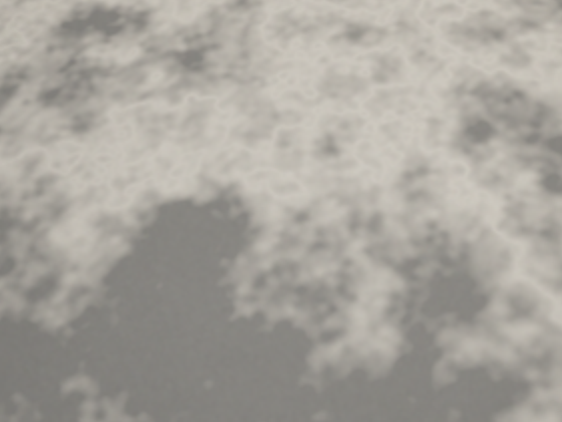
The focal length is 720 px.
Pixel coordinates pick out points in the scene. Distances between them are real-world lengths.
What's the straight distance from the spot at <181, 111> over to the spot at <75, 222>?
The 3D distance between the spot at <181, 111> and the spot at <75, 222> comes to 0.065 meters.
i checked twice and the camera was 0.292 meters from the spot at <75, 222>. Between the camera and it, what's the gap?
The distance from the camera to the spot at <75, 222> is 0.292 meters.
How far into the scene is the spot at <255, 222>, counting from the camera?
The spot at <255, 222> sits 0.277 meters from the camera.
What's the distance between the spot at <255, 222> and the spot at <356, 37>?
The direct distance between the spot at <255, 222> and the spot at <356, 37> works out to 0.104 meters.
